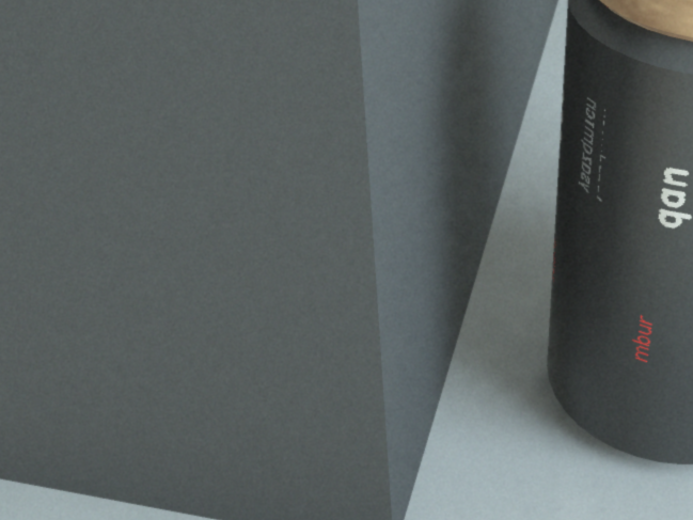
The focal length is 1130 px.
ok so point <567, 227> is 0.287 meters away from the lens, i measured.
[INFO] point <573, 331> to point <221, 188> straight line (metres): 0.115
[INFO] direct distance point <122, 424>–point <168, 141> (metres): 0.095
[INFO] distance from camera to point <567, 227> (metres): 0.287
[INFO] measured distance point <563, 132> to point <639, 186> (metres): 0.03
